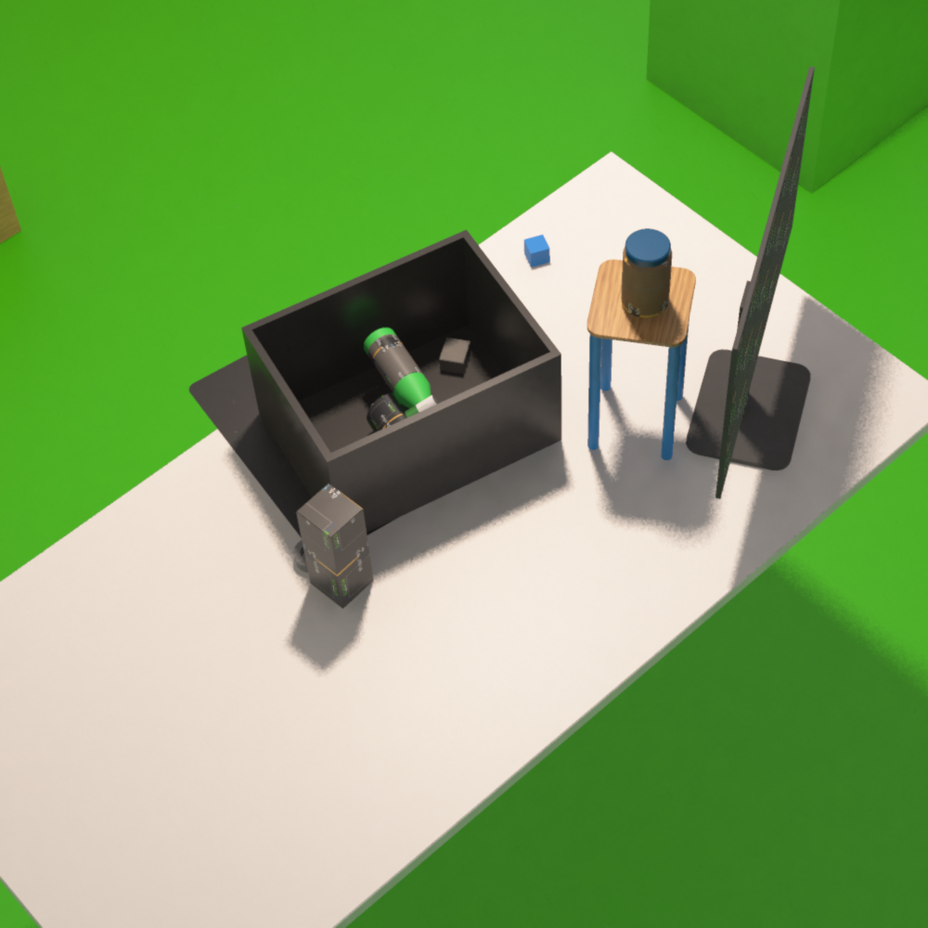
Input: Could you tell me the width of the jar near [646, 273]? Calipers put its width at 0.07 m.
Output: It's 0.07 m.
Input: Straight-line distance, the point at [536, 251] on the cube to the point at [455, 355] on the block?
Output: It comes to 0.27 m.
